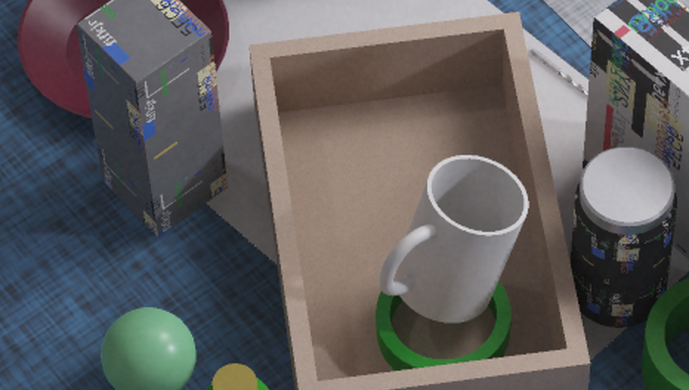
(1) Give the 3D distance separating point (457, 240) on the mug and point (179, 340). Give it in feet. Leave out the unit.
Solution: 0.7
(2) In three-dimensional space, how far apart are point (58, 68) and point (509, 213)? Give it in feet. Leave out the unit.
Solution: 1.3
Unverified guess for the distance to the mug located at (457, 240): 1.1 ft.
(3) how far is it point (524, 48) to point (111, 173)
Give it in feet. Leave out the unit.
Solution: 1
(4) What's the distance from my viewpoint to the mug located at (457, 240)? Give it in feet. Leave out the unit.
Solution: 6.8
